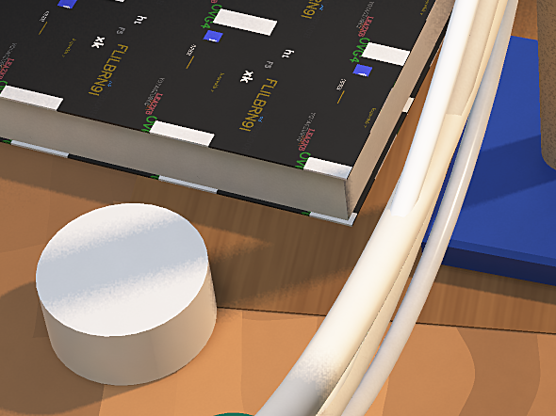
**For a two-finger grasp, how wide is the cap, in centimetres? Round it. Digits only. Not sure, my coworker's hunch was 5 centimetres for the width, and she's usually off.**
6

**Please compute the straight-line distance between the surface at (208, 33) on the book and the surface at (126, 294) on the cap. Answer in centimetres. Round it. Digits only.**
13

